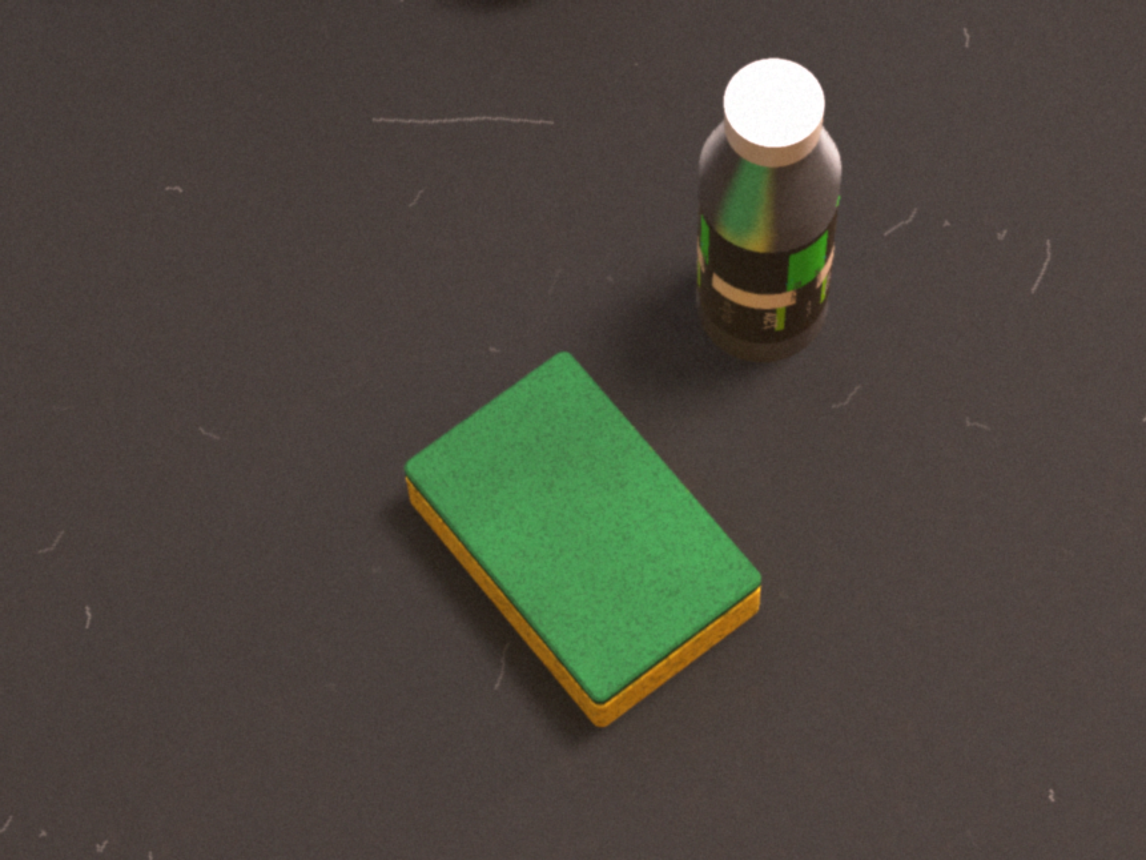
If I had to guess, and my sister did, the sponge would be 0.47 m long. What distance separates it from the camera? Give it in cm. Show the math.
True span ≈ 10.8 cm
Endpoints: (479, 410), (689, 663)
Span in pixels = √((689 - 479)² + (663 - 410)²) = 329 px
Focal length ≈ 3250 px
Distance from the camera = focal length × true span / span in pixels = 3250 × 10.8 / 329 = 106.7 cm
